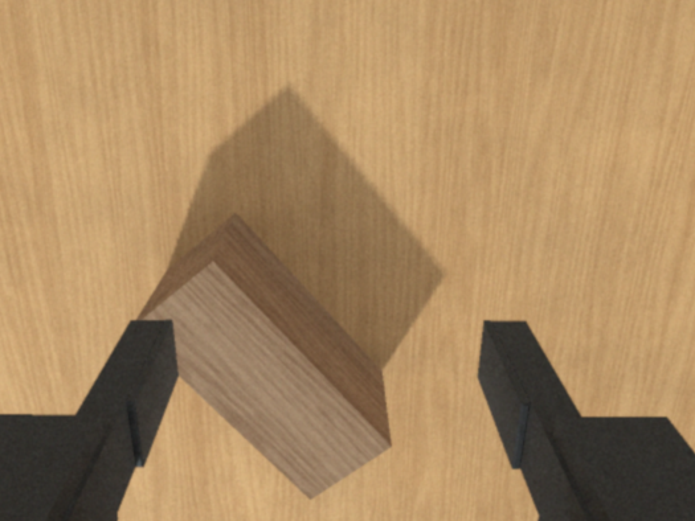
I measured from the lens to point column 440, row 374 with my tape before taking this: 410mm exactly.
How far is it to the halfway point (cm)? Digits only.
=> 20.5
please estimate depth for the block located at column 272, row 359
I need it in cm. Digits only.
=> 31.8
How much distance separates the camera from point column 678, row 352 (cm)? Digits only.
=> 40.7
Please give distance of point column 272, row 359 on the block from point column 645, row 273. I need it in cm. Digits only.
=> 22.3
